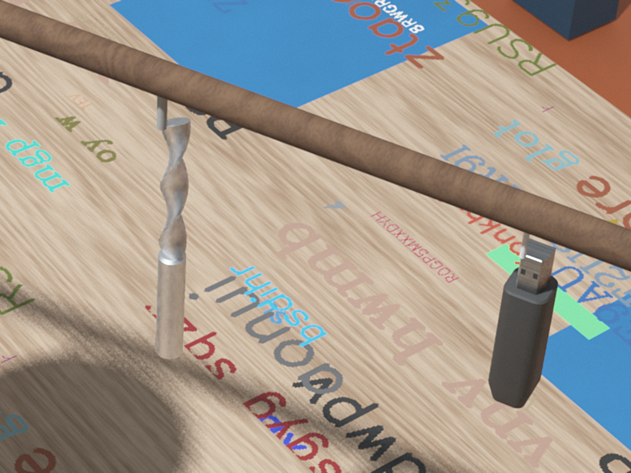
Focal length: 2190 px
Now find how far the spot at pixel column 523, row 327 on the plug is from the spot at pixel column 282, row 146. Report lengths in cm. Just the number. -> 34.2
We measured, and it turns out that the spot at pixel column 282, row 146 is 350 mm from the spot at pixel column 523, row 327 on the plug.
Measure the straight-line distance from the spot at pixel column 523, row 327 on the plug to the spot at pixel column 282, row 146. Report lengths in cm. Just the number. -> 35
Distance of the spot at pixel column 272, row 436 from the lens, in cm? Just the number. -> 80.9
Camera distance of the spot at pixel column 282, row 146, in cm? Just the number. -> 94
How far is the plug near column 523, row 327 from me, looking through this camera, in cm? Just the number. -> 60.3
